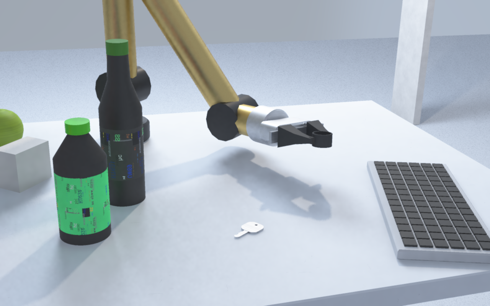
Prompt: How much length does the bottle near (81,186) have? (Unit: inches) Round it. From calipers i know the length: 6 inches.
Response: 6 inches

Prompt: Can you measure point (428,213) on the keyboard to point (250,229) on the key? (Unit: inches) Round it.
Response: 9 inches

